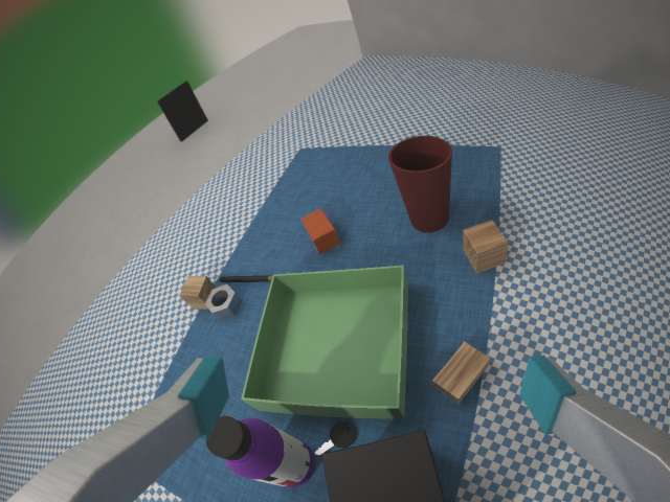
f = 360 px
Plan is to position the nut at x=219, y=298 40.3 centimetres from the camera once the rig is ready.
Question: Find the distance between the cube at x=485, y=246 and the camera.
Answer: ~35.2 centimetres

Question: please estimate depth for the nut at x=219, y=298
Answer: ~45.2 centimetres

